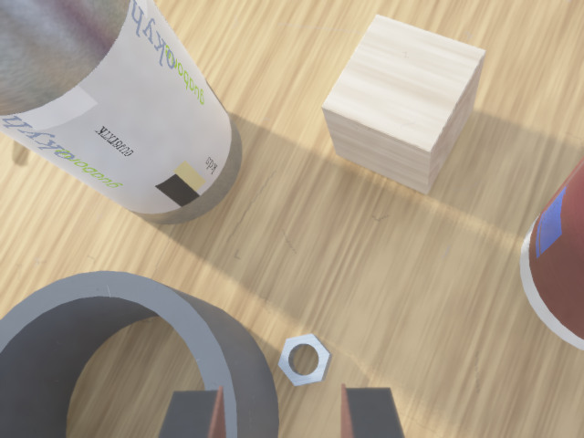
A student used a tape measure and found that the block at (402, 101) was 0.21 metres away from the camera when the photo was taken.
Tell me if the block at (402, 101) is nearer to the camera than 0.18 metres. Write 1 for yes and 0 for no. 0
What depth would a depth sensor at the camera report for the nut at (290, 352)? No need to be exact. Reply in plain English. 0.23 metres.
